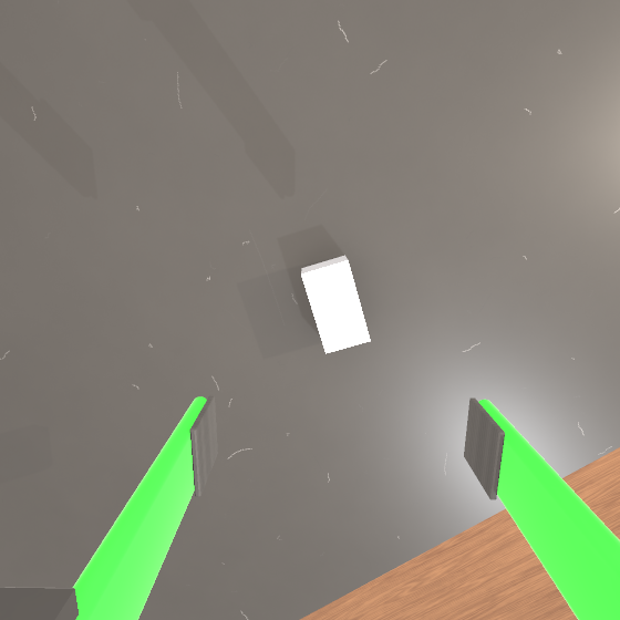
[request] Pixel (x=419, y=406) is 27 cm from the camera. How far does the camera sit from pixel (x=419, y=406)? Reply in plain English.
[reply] Measured from the camera, pixel (x=419, y=406) is 27 cm away.
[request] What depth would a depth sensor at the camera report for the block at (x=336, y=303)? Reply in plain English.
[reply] The camera depth at the block at (x=336, y=303) is 23 cm.
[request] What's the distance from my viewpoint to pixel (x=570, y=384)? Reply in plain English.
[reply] The camera depth at pixel (x=570, y=384) is 26.5 cm.
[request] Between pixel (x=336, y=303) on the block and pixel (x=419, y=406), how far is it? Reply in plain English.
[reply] Taking depth into account, pixel (x=336, y=303) on the block and pixel (x=419, y=406) are 9.9 cm apart.
